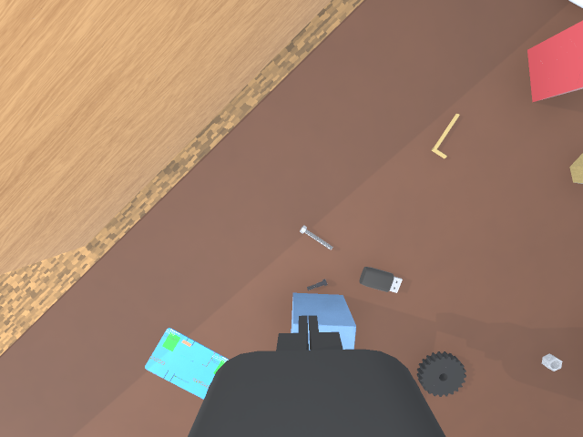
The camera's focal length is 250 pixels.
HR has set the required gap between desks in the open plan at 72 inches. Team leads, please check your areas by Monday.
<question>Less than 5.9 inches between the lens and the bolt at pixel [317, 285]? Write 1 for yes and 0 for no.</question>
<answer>0</answer>
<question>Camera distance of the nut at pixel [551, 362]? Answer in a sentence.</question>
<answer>I'd say 9.7 inches.</answer>
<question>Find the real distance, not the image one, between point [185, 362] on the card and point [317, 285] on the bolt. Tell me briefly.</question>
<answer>Roughly 6.2 inches.</answer>
